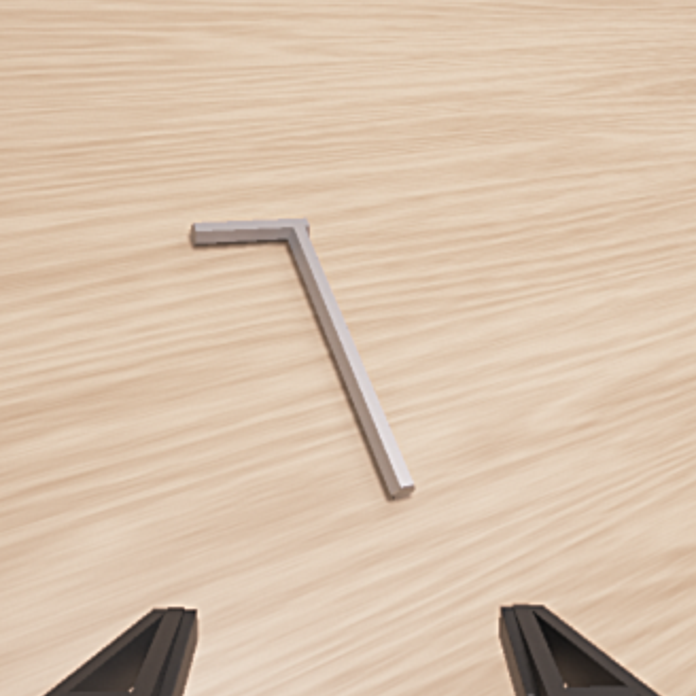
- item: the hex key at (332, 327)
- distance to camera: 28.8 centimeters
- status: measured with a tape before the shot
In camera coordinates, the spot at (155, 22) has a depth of 38.2 centimeters.
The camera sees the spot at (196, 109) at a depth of 35.1 centimeters.
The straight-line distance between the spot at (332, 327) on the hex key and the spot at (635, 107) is 27.3 centimeters.
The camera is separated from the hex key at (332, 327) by 28.8 centimeters.
